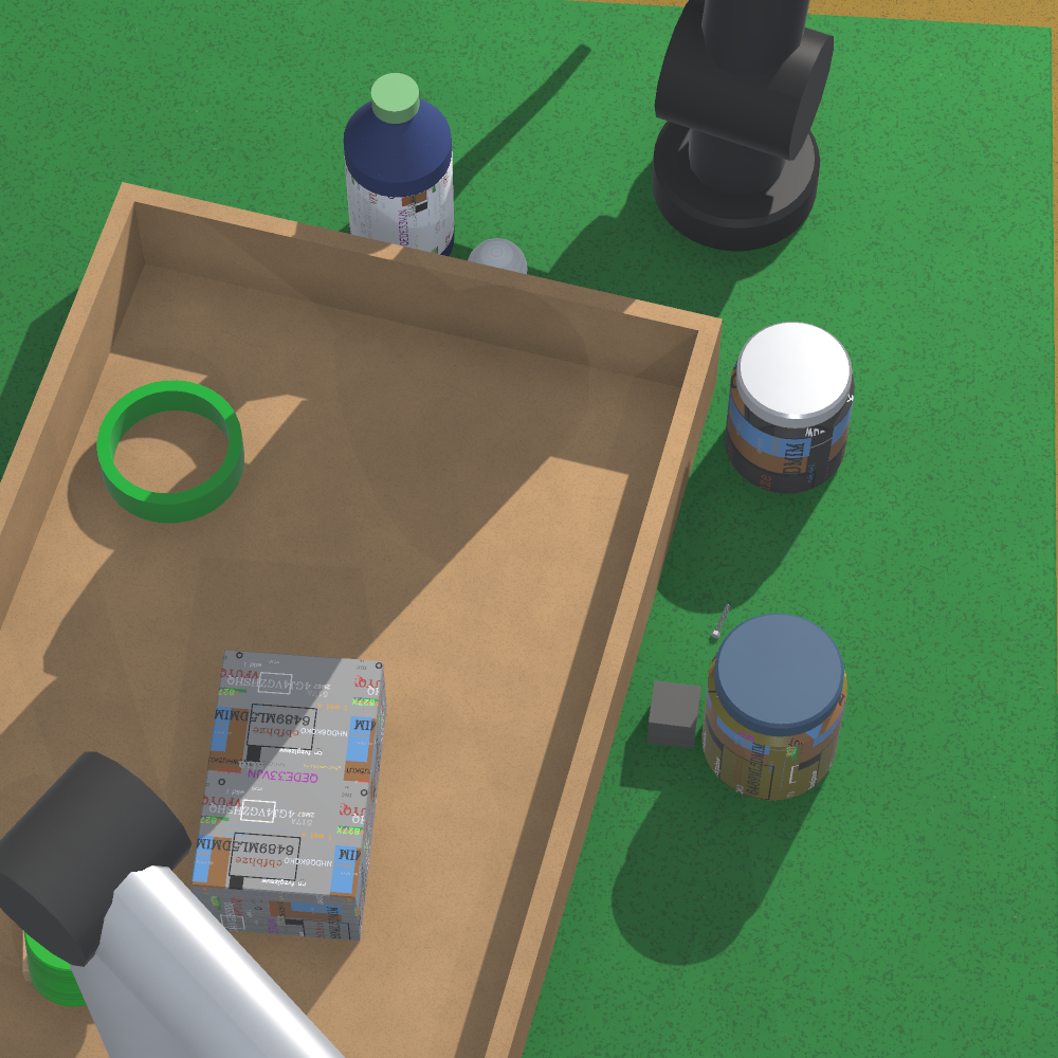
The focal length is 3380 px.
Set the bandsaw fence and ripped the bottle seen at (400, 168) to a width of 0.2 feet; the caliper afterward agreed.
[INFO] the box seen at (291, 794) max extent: 0.5 feet
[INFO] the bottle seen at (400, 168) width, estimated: 0.2 feet
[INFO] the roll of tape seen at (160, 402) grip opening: 0.3 feet
